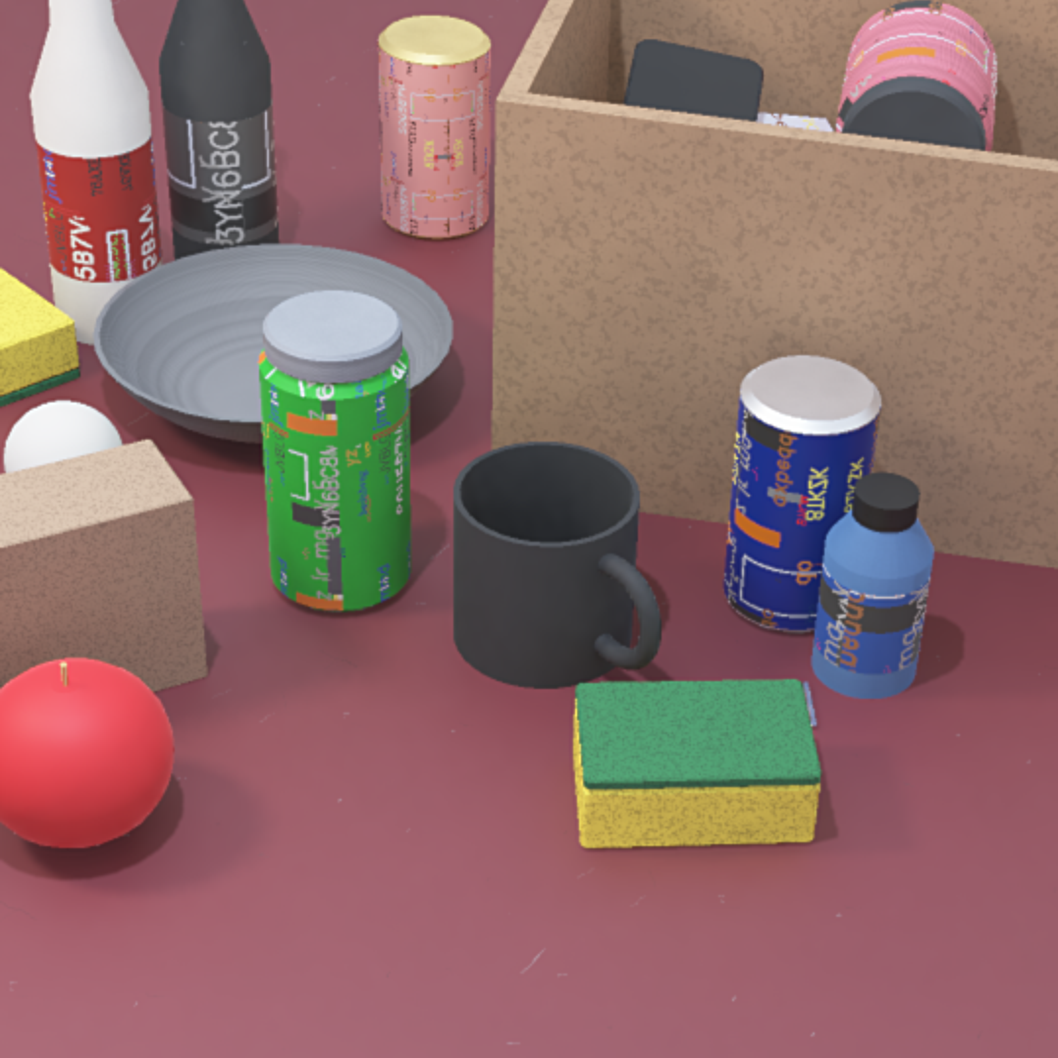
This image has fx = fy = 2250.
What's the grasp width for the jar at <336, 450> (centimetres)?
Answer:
approx. 7 cm
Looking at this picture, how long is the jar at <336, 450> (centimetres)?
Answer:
approx. 15 cm
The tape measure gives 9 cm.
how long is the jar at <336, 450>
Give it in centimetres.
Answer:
9 cm
